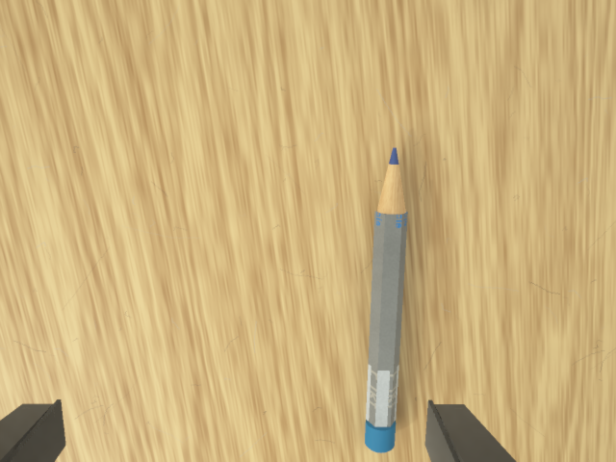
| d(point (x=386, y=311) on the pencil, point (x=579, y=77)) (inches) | 4 |
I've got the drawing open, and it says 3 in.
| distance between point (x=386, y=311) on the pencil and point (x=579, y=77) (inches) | 3 |
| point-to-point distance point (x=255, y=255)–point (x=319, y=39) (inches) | 2 |
